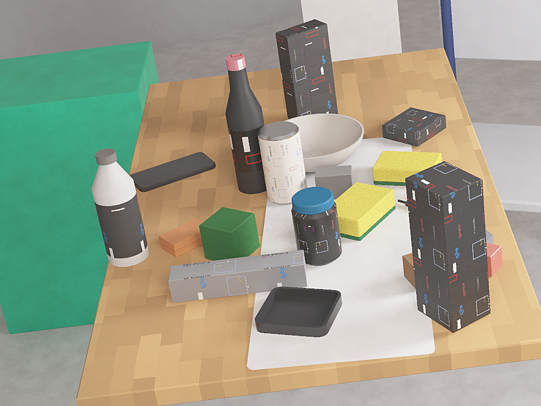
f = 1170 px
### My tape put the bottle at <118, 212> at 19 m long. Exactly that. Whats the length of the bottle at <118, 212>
19 m can't be right. It looks like about 19 centimeters.

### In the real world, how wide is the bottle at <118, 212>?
about 6 centimeters

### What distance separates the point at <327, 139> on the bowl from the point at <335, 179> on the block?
about 20 centimeters

